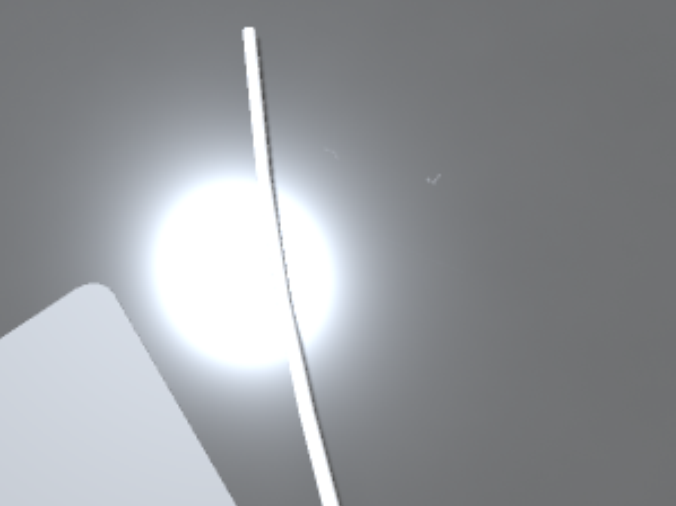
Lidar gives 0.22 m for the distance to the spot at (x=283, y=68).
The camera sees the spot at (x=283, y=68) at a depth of 0.22 m.
